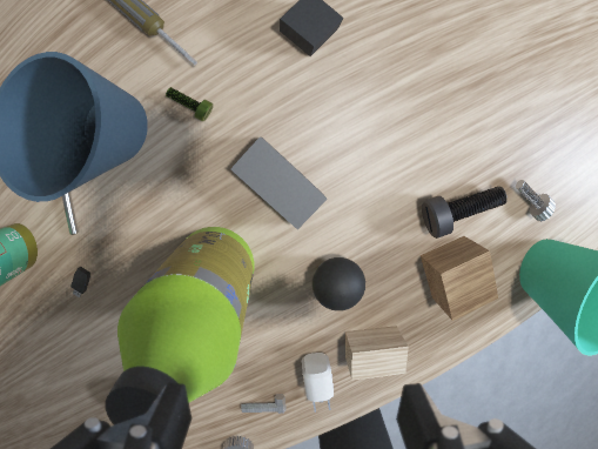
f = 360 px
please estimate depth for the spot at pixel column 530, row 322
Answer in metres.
1.057
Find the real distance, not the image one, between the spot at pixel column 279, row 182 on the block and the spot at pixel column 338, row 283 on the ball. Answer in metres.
0.079
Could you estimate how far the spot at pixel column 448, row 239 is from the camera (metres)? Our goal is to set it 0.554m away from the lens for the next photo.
0.28
